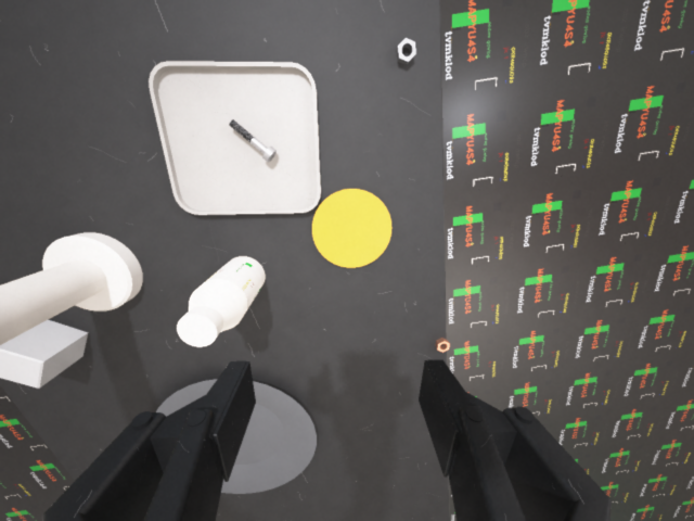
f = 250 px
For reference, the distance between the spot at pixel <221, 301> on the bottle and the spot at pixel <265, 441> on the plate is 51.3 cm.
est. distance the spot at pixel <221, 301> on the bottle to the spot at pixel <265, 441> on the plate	51.3 cm
